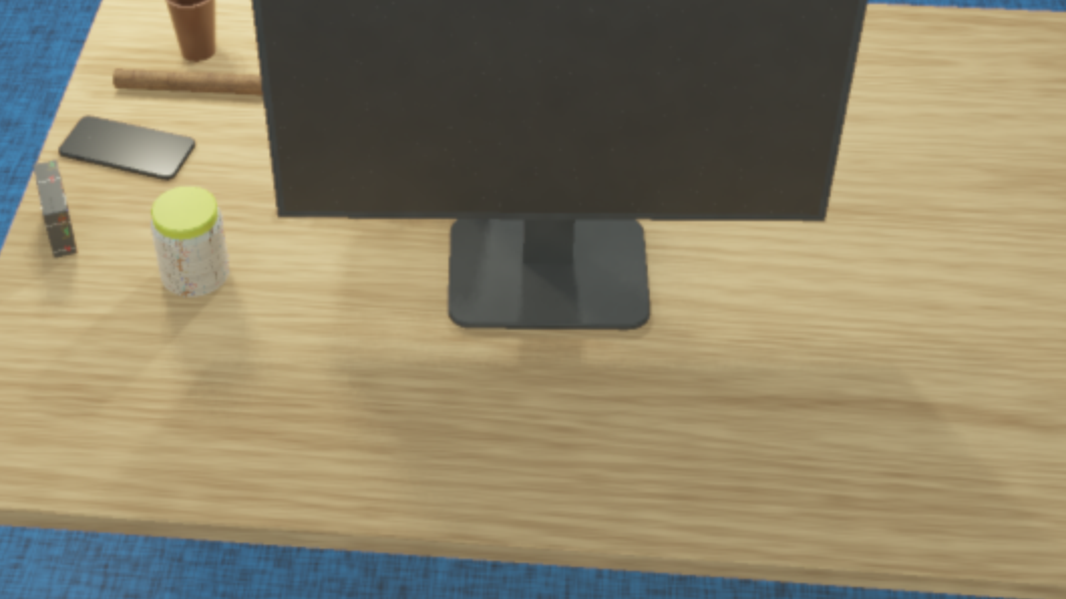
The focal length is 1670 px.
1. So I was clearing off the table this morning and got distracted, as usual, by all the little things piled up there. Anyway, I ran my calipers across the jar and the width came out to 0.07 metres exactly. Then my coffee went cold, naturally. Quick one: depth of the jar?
1.71 metres
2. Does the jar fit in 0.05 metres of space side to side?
no
